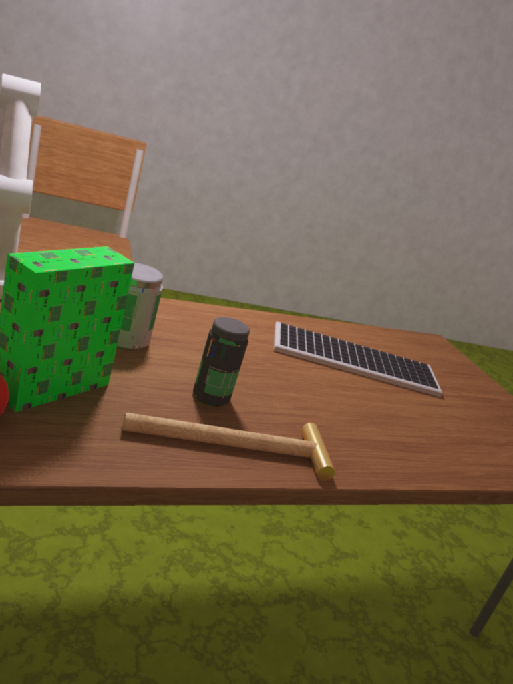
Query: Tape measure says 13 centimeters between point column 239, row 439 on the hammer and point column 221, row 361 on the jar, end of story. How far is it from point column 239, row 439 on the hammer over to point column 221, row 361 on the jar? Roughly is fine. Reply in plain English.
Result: The answer is 13 centimeters.
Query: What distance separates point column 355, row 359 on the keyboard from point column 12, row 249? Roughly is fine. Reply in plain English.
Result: 70 centimeters
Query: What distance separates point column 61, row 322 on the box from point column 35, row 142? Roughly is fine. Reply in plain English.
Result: 177 centimeters
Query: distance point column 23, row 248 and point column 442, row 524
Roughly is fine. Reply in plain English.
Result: Straight line: 177 centimeters.
